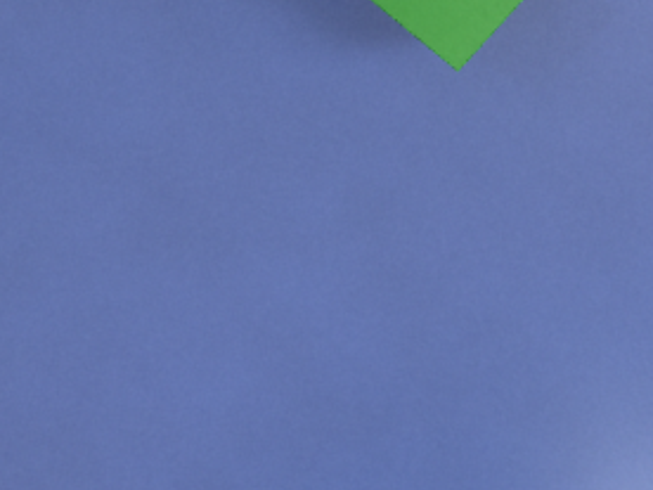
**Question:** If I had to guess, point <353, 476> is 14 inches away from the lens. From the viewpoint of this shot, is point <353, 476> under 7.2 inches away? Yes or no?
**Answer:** no

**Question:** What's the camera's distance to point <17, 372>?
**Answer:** 11 inches

